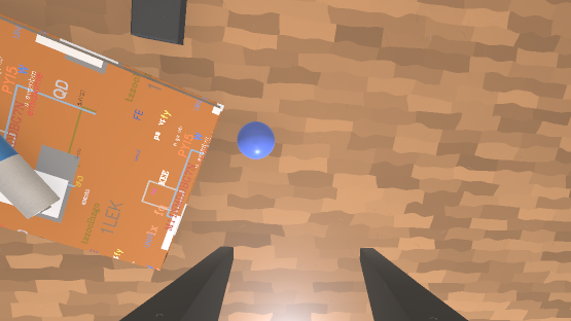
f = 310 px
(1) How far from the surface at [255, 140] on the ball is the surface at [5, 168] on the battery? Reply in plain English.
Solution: Straight-line distance, the surface at [5, 168] on the battery to the surface at [255, 140] on the ball: 15.3cm.
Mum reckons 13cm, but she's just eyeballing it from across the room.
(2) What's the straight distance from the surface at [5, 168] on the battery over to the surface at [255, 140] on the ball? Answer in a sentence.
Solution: From the surface at [5, 168] on the battery to the surface at [255, 140] on the ball it is 15.3cm.
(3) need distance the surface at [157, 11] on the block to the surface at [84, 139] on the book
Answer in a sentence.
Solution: A straight line from the surface at [157, 11] on the block to the surface at [84, 139] on the book would be 9.7cm long.
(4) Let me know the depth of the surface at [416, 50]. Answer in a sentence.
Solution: The range from the camera to the surface at [416, 50] is 24.4cm.
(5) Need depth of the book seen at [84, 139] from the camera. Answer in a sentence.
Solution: The book seen at [84, 139] has a depth from the camera of 21.5cm.
